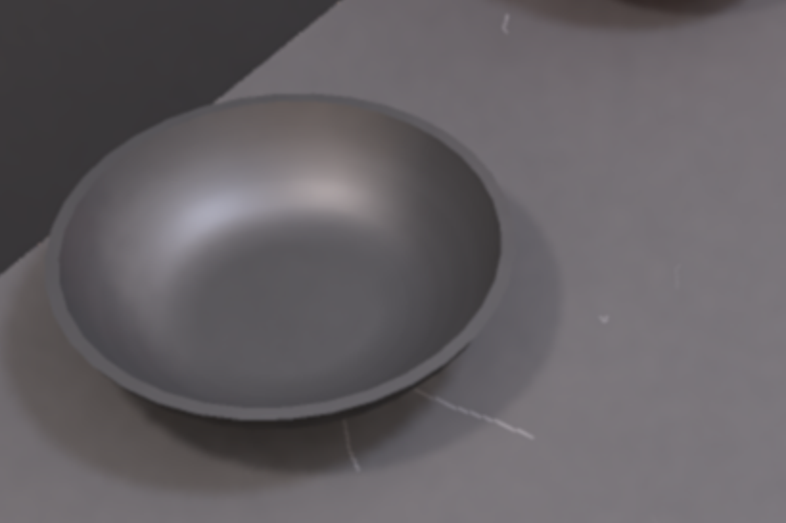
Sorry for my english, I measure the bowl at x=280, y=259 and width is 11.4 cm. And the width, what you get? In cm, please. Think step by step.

Real size ~ 11.4 cm (given)
There's nothing to calculate: the width is 11.4 cm.
